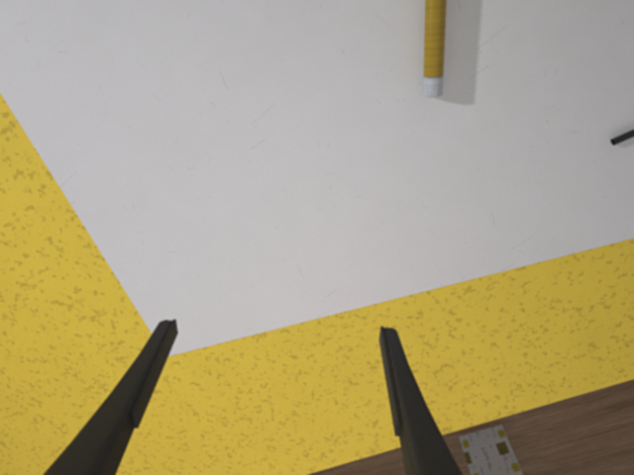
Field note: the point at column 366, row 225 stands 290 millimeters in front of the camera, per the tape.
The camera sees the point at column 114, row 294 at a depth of 319 millimeters.
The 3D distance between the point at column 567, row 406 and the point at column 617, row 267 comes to 1229 millimeters.
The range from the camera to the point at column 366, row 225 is 290 millimeters.
